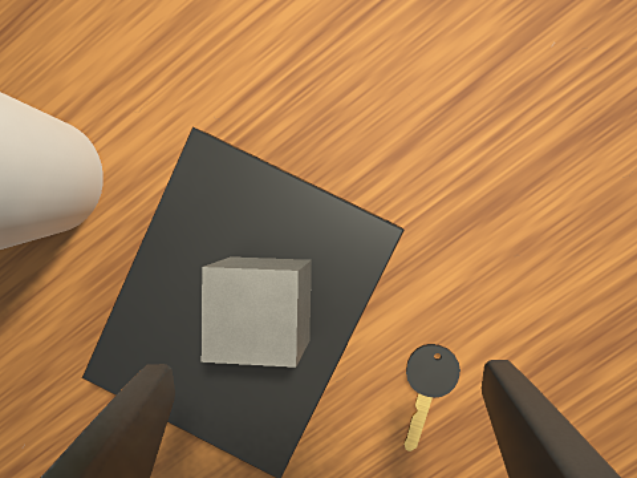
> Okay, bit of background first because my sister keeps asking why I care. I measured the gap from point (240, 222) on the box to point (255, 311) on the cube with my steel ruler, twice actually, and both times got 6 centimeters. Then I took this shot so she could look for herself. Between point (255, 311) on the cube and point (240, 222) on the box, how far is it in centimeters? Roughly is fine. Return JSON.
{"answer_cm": 6}
